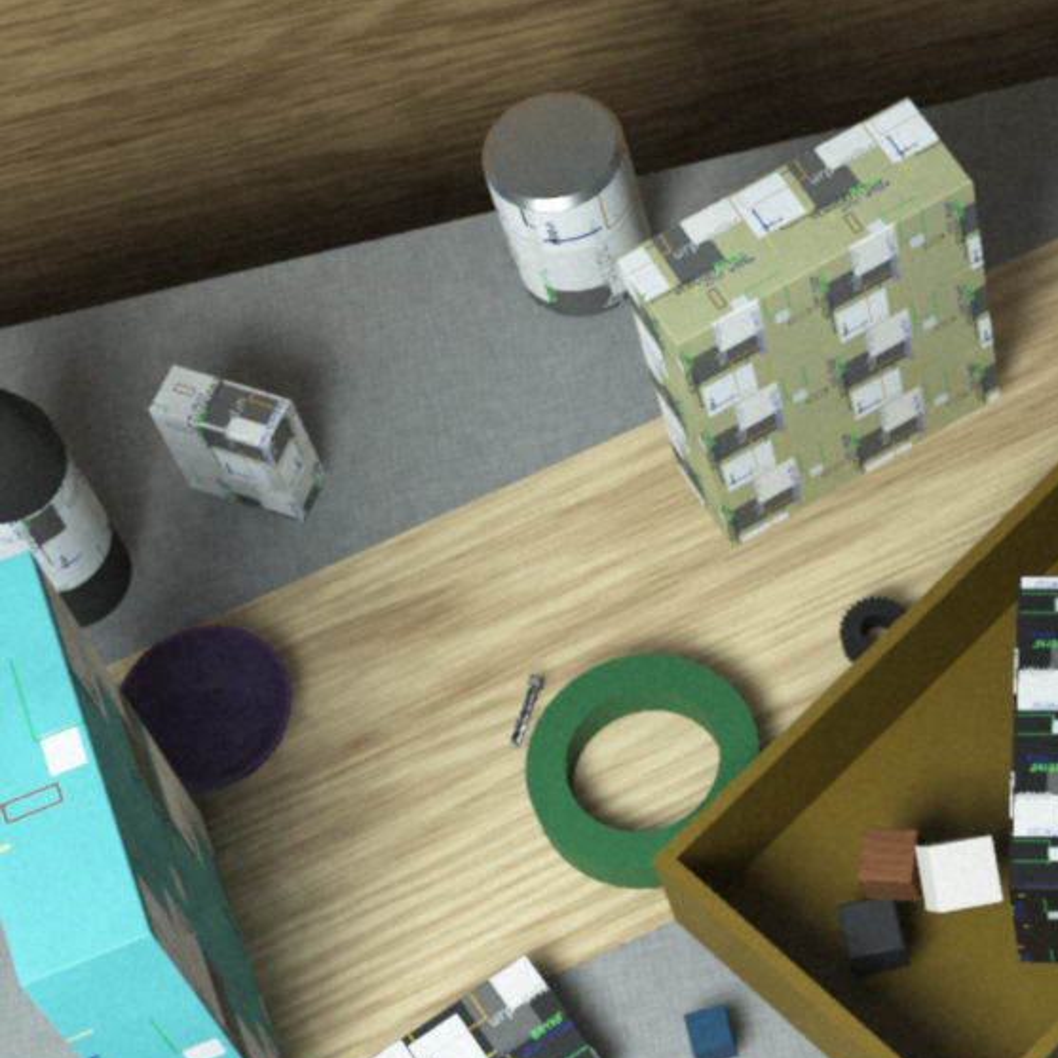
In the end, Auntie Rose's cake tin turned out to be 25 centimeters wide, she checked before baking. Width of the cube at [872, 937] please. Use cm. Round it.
About 3 centimeters across.
